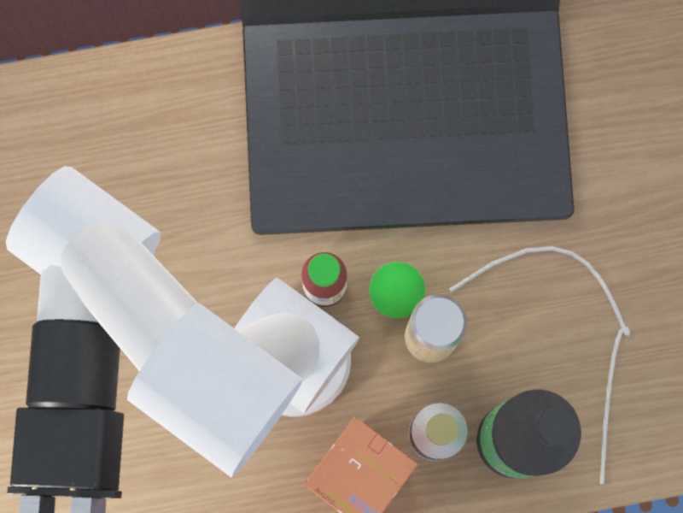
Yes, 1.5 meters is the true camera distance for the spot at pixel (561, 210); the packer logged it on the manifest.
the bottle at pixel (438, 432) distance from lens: 1.37 meters
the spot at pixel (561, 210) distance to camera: 1.5 meters
